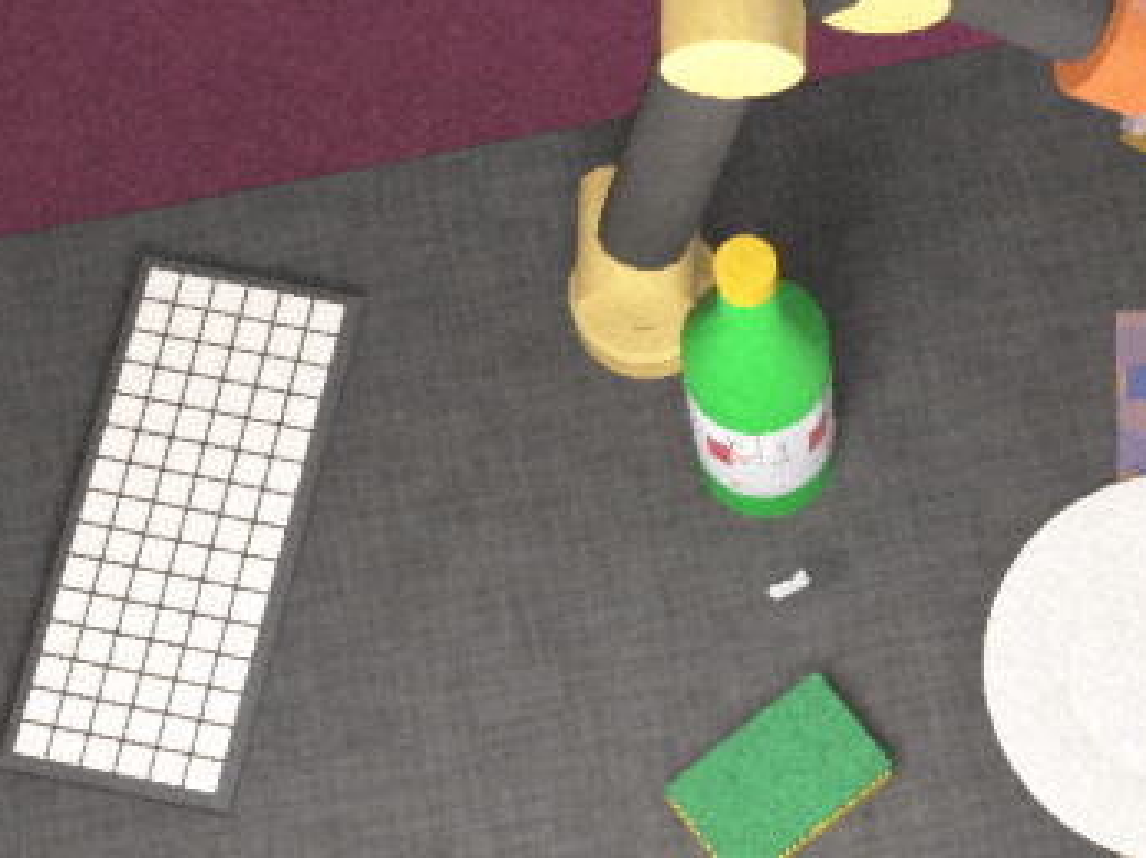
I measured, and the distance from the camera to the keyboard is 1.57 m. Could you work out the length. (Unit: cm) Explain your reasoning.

Depth = 157.0 cm (from the question)
Opposite edges: (112, 794), (250, 274)
Size in pixels = √((250 − 112)² + (794 − 274)²) = 538 px
Focal length ≈ 3760 px
Physical size = depth × size in pixels / focal length = 157.0 × 538 / 3760 = 22.5 cm
